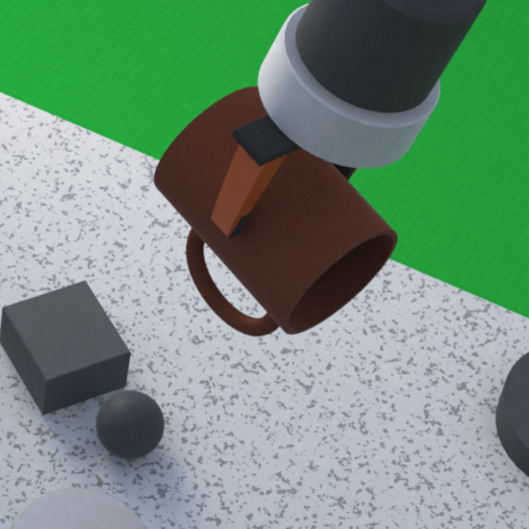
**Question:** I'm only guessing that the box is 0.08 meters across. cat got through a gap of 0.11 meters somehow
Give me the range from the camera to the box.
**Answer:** 1.54 meters

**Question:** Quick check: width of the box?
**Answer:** 0.07 meters

